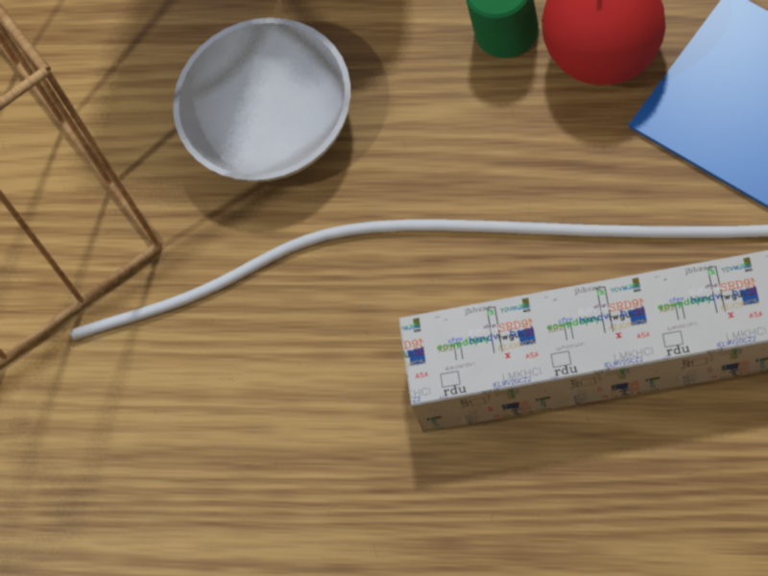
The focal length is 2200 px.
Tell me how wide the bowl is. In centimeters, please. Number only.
9.1
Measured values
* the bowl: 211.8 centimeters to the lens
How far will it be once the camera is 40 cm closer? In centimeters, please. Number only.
171.8
